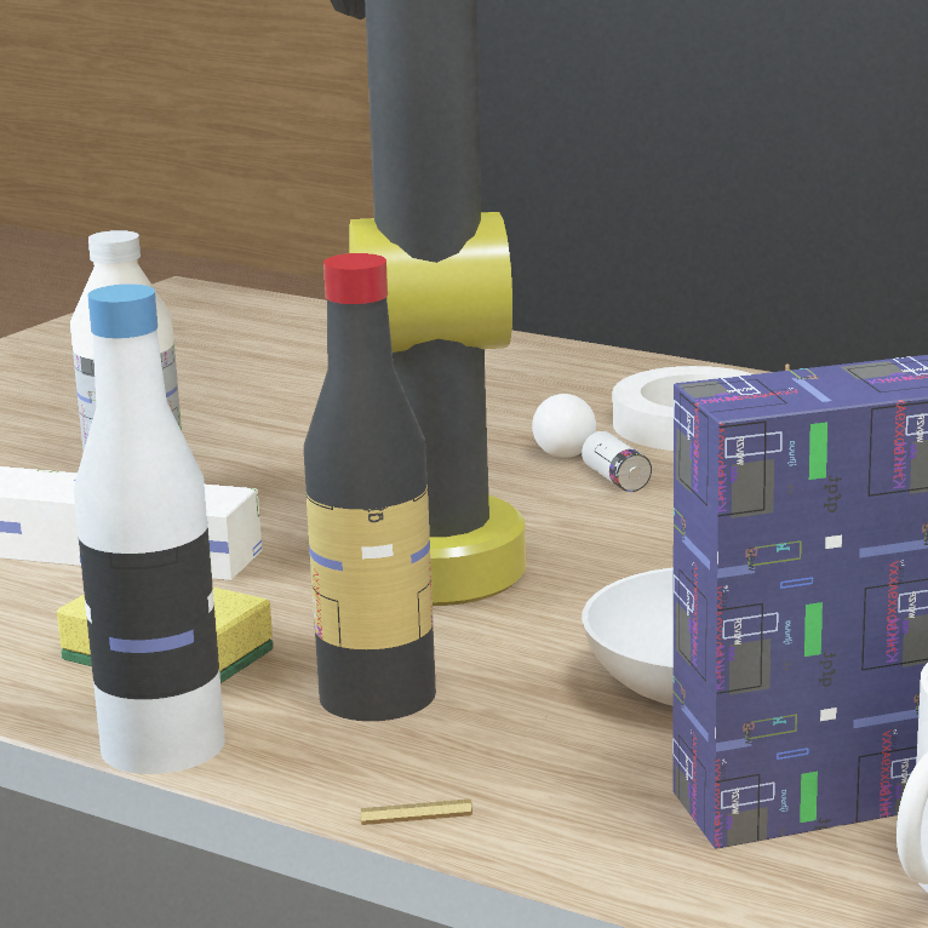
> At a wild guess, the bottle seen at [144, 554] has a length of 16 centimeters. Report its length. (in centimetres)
approx. 23.6 centimeters
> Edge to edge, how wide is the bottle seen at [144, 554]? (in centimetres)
approx. 5.8 centimeters
